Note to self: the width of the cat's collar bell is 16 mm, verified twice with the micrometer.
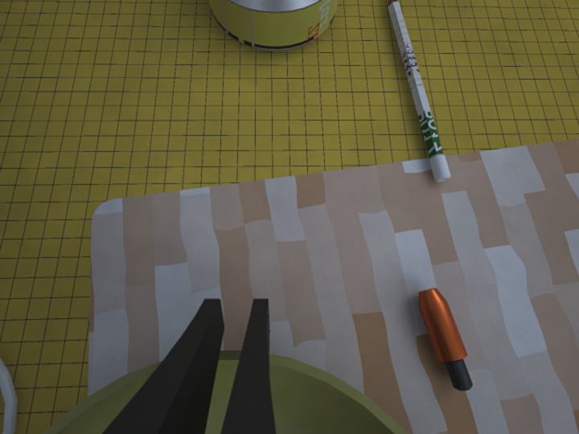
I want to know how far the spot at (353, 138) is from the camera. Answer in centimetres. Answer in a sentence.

It's roughly 17.9 cm from the lens.

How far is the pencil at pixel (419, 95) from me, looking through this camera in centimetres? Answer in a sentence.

I'd estimate 17.9 cm.

